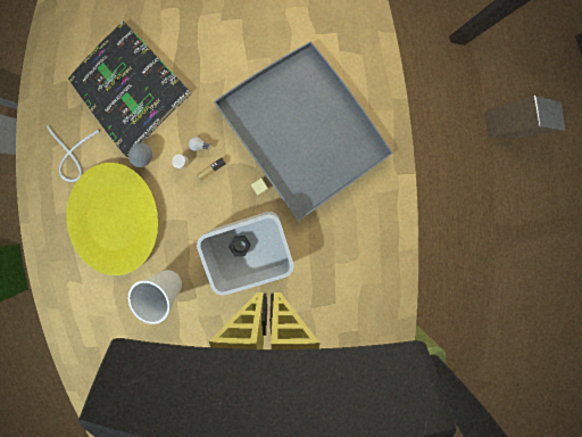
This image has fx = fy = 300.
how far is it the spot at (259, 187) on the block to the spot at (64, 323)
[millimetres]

534 millimetres.

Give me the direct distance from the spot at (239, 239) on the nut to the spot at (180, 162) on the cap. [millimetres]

163 millimetres.

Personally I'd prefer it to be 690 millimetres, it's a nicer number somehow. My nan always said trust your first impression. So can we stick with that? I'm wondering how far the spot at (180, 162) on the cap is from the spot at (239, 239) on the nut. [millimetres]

163 millimetres.

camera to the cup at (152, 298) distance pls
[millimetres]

462 millimetres.

